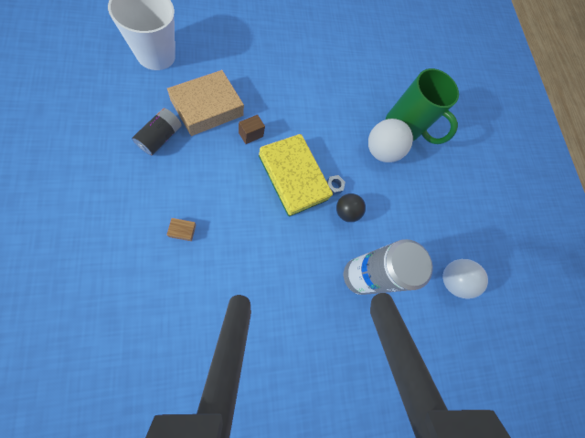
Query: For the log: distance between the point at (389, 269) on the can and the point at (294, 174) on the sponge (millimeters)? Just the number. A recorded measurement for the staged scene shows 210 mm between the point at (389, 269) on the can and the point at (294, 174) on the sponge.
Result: 210
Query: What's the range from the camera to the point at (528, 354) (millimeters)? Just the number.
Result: 479
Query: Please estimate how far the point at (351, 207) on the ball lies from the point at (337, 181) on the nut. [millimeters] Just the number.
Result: 68
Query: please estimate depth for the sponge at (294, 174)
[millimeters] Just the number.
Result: 458
